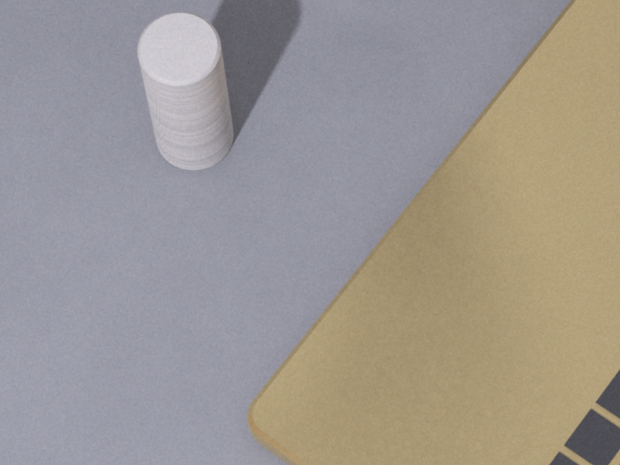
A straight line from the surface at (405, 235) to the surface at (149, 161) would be 9.9 cm long.
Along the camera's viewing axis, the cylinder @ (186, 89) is 83.8 cm out.
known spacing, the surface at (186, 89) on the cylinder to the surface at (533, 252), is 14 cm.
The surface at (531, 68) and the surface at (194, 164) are 13.1 cm apart.
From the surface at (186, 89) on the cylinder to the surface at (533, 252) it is 14 cm.
